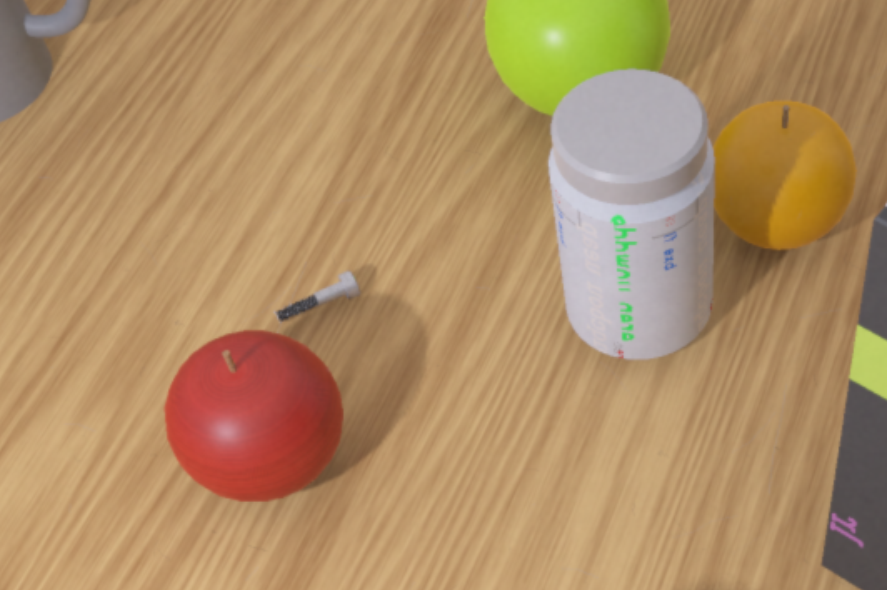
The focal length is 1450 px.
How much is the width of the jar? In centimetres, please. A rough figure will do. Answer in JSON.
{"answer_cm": 6}
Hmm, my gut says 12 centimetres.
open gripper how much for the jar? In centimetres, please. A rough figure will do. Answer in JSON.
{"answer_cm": 6}
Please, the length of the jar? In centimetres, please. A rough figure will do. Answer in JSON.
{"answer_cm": 11}
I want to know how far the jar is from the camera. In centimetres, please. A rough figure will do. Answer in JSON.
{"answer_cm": 51}
